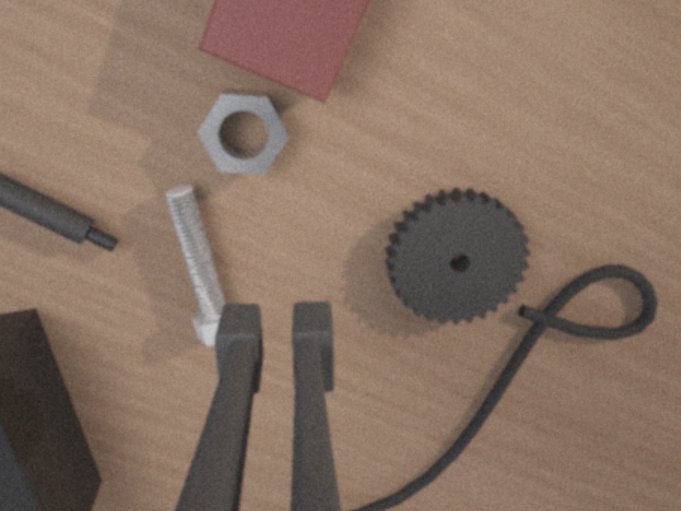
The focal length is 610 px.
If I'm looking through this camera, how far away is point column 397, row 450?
0.27 m.
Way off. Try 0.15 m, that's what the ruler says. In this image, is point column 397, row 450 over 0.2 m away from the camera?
No.
